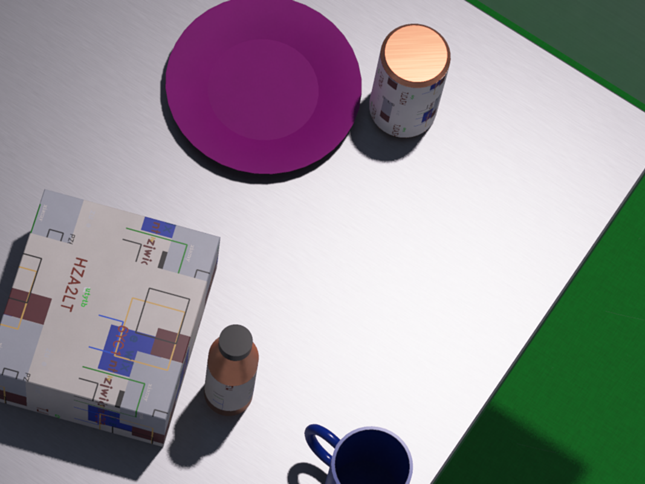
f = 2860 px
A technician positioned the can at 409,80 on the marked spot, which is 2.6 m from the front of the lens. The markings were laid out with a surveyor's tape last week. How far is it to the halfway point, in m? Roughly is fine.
1.3
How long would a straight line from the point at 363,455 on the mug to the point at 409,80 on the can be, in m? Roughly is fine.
0.3
